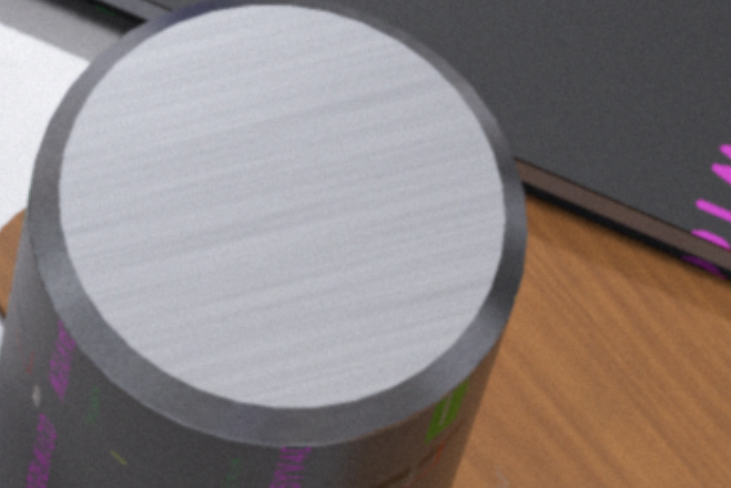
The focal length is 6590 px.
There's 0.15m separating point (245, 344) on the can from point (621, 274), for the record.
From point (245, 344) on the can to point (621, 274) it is 0.15m.
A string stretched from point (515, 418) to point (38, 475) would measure 0.11m.
